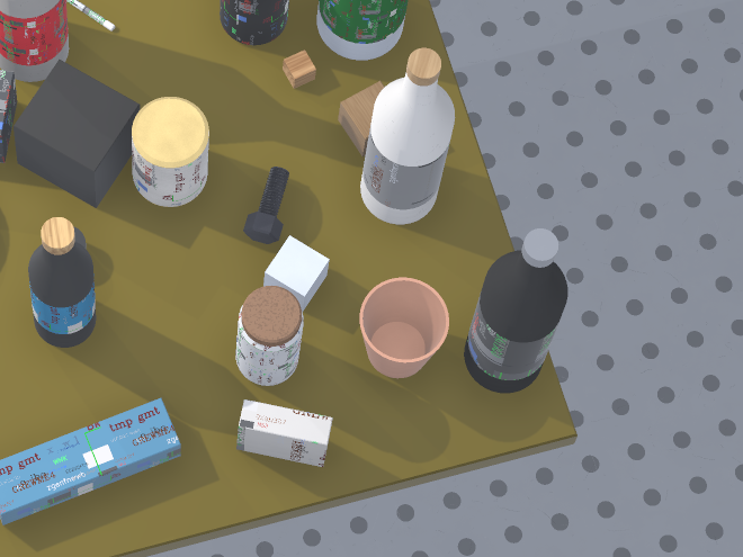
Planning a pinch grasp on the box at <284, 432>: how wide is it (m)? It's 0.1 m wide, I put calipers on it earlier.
0.1 m.
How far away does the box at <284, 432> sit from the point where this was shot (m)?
3.21 m.
